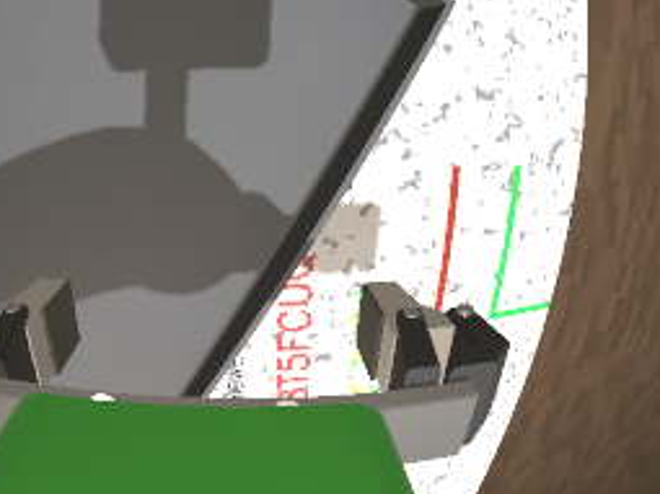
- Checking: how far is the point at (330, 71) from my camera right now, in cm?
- approx. 14.7 cm
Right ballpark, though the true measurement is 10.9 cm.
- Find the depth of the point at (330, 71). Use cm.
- 10.9 cm
